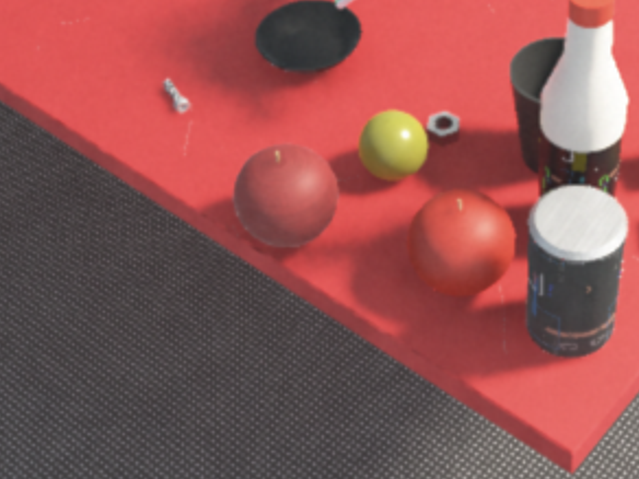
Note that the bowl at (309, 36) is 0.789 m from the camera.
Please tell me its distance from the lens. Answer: 0.789 m
